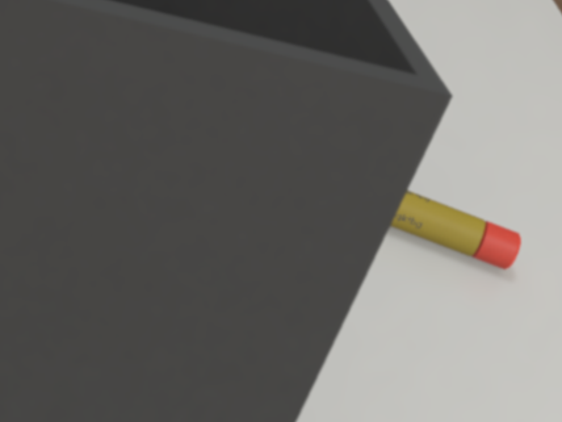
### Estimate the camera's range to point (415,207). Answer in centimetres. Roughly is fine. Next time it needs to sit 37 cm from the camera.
roughly 50 cm

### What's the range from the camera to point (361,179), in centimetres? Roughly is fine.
roughly 28 cm

